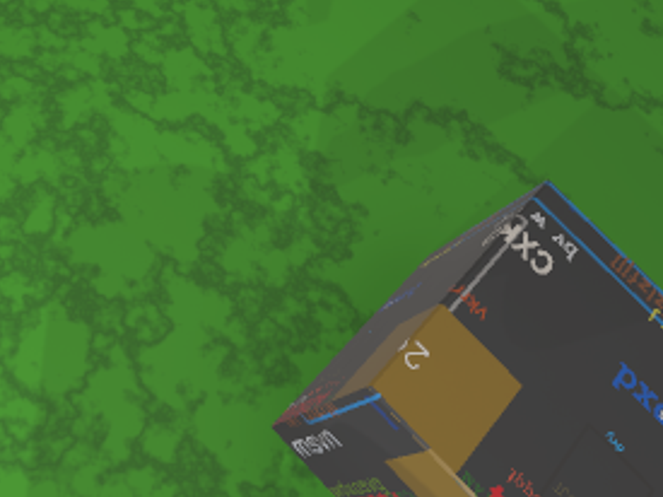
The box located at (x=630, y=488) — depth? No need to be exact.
22cm
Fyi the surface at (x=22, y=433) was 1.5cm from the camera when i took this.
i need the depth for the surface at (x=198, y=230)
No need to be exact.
26cm
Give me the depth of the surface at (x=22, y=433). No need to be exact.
Roughly 22cm. The 1.5cm figure must have the wrong number or unit.
